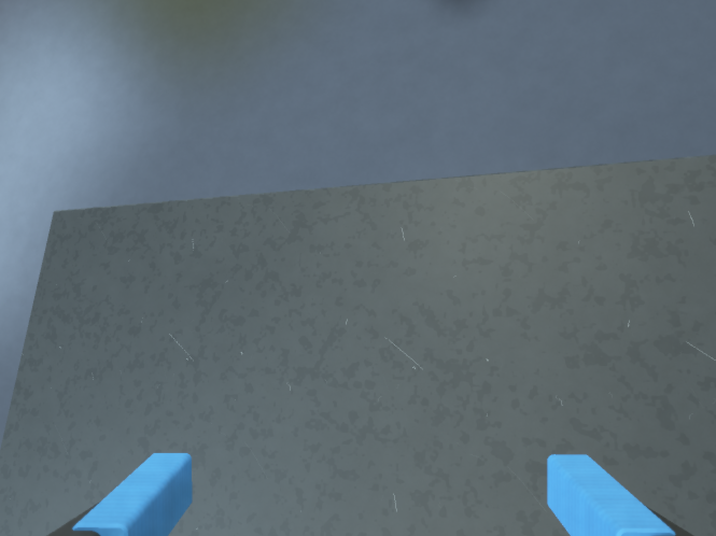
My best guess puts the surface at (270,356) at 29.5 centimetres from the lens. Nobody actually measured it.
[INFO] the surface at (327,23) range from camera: 149.4 centimetres
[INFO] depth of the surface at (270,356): 38.6 centimetres
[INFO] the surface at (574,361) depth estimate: 32.2 centimetres
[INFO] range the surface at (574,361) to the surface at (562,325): 2.4 centimetres
